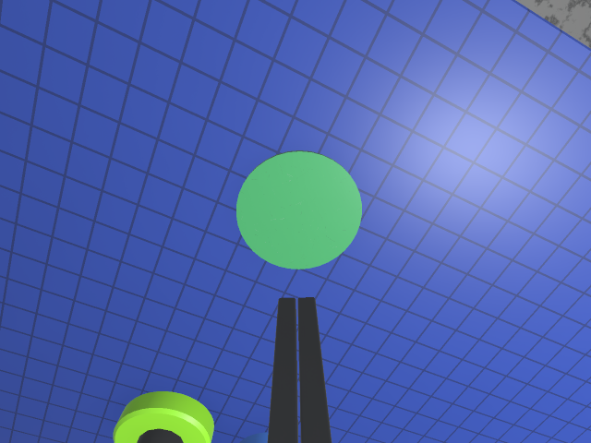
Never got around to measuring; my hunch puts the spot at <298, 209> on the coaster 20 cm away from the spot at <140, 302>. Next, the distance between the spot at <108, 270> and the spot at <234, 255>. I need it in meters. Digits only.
0.1
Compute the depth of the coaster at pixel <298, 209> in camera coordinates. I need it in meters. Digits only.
0.234
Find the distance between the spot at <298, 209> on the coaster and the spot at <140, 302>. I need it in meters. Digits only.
0.153
